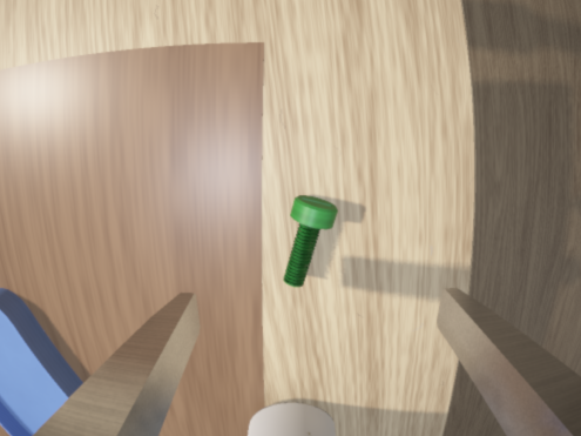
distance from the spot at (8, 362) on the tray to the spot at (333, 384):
23.7 cm
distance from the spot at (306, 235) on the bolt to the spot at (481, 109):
88.7 cm
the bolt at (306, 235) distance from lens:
14.8 cm
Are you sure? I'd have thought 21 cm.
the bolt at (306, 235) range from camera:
14.8 cm
